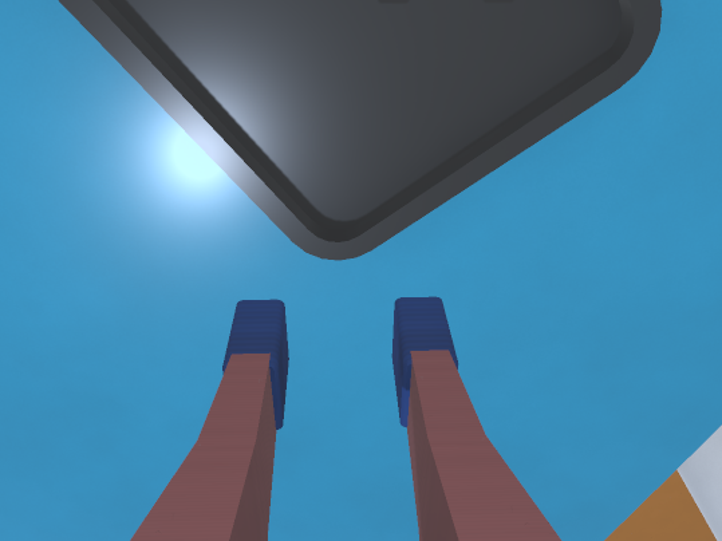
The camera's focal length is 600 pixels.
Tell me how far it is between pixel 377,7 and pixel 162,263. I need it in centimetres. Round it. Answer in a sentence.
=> That's roughly 11 centimetres.
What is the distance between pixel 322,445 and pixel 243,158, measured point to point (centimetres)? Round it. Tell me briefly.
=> About 14 centimetres, straight-line.
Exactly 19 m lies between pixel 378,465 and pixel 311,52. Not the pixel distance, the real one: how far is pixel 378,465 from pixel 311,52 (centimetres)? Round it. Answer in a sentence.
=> I think there's been a mix-up: it looks like 19 centimetres, not 19 m.
